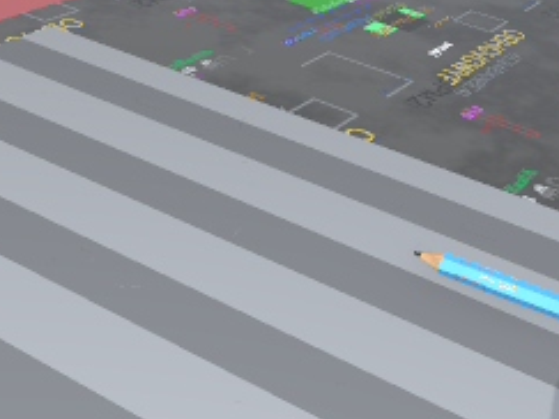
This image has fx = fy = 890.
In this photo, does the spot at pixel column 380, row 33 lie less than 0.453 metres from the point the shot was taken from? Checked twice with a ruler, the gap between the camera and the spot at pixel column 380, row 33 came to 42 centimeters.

yes

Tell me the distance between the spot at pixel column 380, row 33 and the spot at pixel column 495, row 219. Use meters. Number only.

0.162

